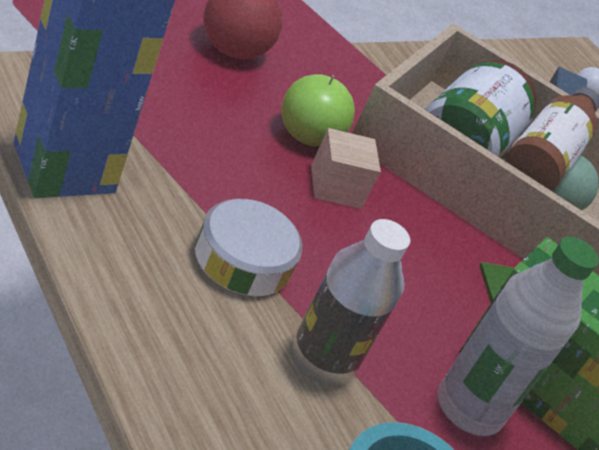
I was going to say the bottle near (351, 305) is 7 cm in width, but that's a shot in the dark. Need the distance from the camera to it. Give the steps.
Physical size ≈ 5.5 cm
Opposite edges: (321, 284), (387, 318)
Size in the image = √((387 - 321)² + (318 - 284)²) = 74 px
Focal length ≈ 1040 px
Depth = focal length × physical size / size in the image = 1040 × 5.5 / 74 = 77.3 cm
